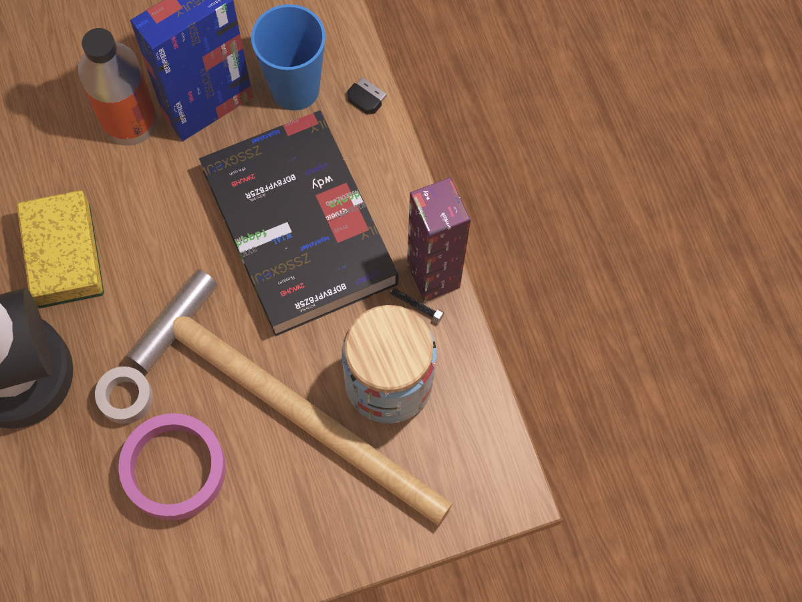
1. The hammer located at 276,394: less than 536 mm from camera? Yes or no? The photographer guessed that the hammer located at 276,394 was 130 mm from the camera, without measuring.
no
